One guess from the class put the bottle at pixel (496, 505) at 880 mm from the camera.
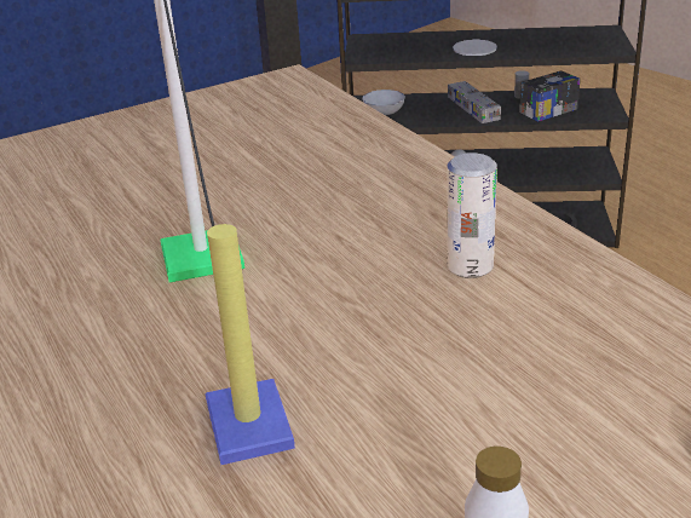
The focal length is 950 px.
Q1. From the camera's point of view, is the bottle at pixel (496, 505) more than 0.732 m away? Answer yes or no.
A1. no

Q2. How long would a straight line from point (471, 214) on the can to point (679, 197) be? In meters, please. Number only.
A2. 1.71

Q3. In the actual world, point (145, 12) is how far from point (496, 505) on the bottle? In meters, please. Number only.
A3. 2.669

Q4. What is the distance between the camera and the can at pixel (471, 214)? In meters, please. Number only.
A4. 1.023

